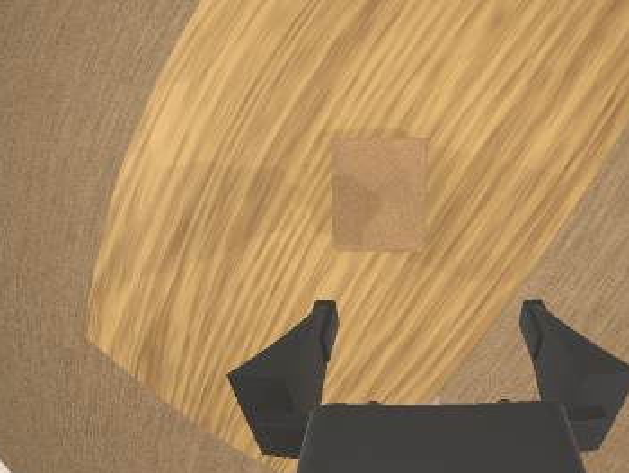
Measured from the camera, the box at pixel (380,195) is 32.8 cm away.
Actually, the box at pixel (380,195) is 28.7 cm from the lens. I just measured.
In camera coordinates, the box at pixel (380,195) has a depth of 28.7 cm.
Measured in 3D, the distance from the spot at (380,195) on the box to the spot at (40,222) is 186.7 cm.
